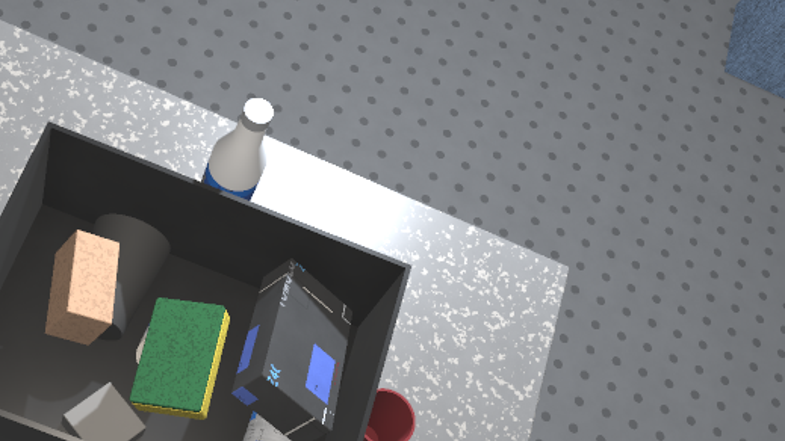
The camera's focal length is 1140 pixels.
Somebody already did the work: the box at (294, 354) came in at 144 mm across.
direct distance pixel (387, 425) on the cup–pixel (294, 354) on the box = 252 mm
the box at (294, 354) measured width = 144 mm
